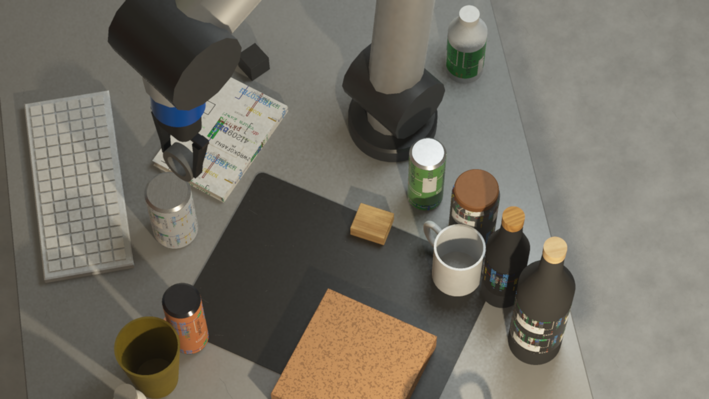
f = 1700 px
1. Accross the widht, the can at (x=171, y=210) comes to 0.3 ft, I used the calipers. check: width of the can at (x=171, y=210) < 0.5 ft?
yep
